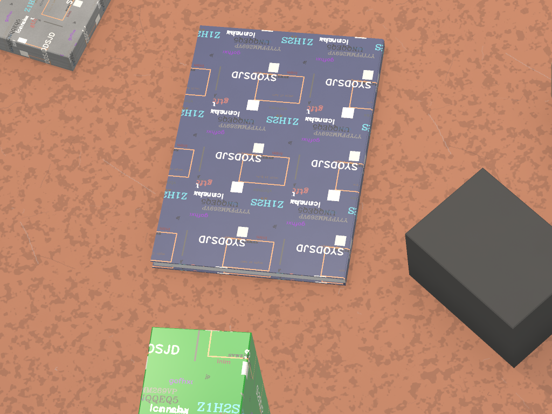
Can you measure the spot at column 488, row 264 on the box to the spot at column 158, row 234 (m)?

Around 0.28 meters

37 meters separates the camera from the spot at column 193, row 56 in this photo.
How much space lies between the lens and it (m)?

37 meters can't be right. It looks like about 1.98 meters.

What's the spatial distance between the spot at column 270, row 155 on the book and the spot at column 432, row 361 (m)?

Around 0.23 meters

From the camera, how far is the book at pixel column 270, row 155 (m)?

Around 1.93 meters

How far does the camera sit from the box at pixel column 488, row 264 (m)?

Around 1.79 meters

